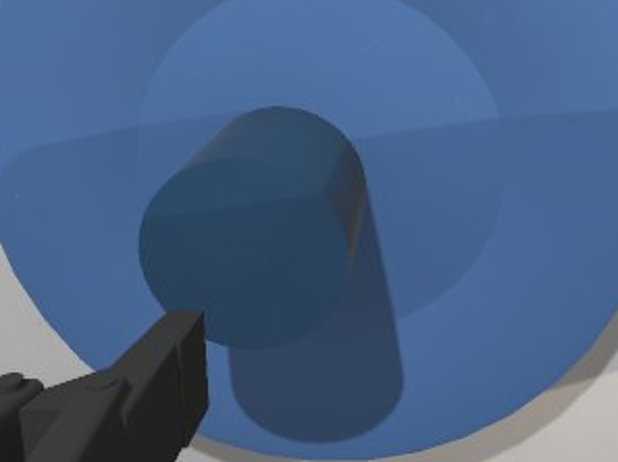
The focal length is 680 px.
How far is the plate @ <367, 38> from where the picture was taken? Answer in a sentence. Relative to the camera, the plate @ <367, 38> sits at a depth of 20.6 centimetres.
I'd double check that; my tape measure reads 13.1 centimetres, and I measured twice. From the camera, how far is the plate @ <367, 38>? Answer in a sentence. Measured from the camera, the plate @ <367, 38> is 13.1 centimetres away.
